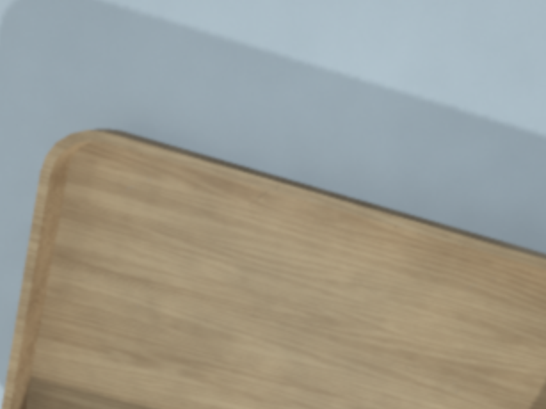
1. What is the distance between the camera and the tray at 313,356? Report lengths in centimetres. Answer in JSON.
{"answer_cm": 23.8}
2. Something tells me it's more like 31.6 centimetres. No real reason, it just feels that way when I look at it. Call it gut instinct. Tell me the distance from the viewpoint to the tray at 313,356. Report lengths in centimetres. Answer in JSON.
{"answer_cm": 23.8}
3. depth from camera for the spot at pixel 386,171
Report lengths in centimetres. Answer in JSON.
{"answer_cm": 22.5}
